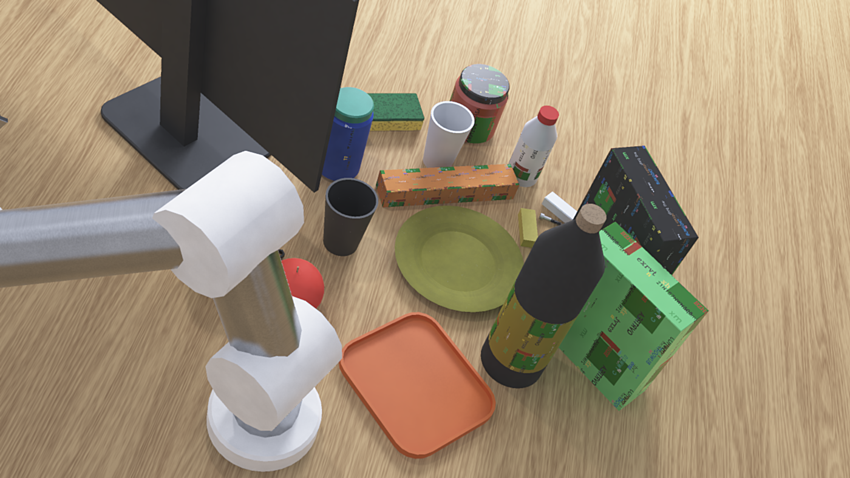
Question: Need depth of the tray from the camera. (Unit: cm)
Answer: The depth is 124.1 cm.

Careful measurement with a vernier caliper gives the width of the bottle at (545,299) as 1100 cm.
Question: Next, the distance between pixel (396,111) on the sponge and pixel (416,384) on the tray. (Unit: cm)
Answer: My estimate is 48 cm.

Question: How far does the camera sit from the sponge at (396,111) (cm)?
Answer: Looks like 151.9 cm.

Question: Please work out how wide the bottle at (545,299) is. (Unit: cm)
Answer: I think there's been a mix-up: it looks like 8.5 cm, not 1100 cm.

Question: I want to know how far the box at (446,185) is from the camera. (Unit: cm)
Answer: The box at (446,185) sits about 143.3 cm away.

